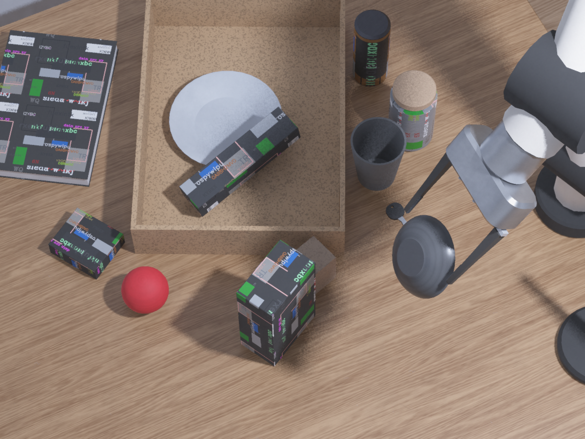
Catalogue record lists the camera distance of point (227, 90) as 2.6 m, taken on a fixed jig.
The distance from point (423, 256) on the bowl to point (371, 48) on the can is 0.6 m.
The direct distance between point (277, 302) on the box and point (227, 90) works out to 0.5 m.
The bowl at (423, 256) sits 2 m from the camera.
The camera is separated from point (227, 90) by 2.6 m.
